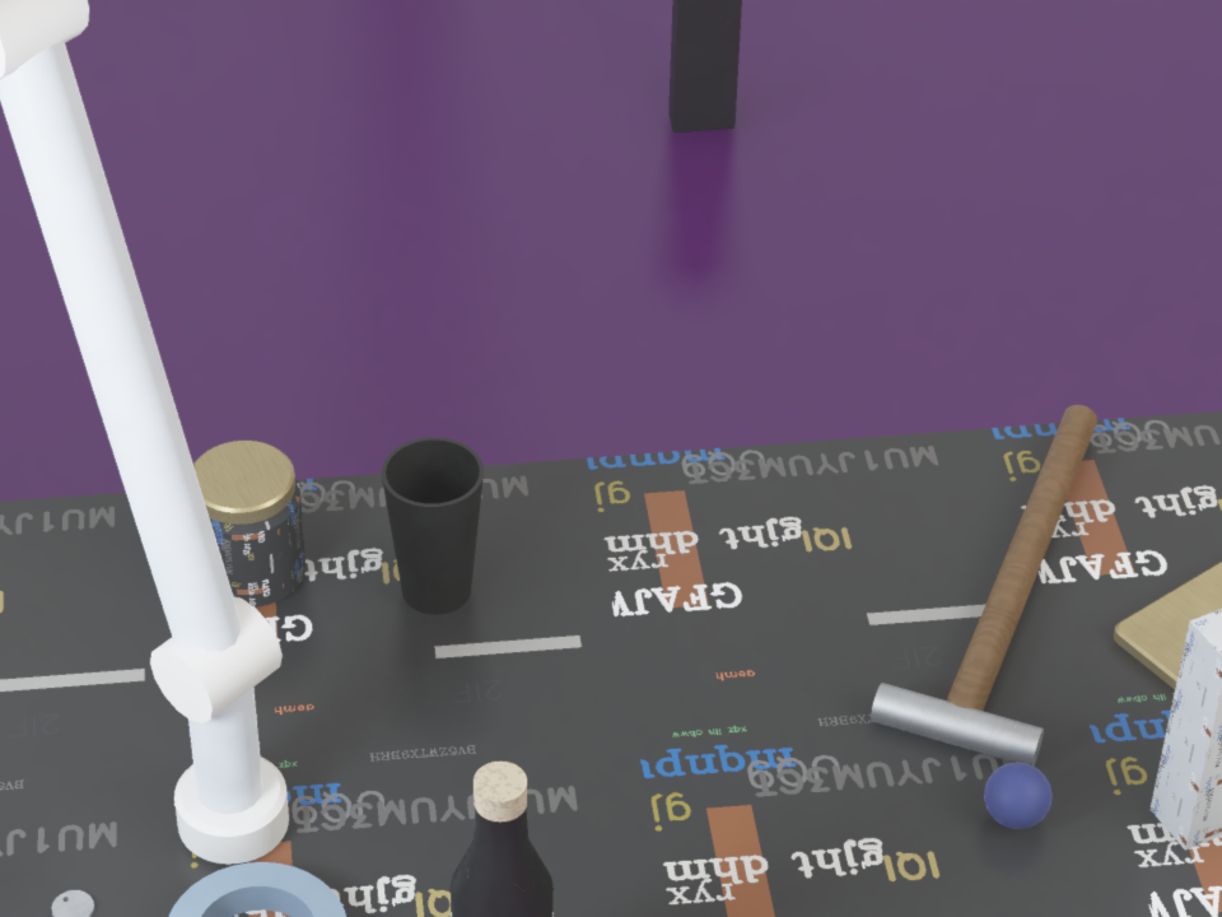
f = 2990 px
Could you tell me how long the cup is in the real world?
Looks like 0.13 metres.
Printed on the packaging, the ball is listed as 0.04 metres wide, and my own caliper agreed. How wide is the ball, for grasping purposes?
0.04 metres, as you mentioned.
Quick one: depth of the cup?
1.94 metres.
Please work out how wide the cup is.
0.06 metres
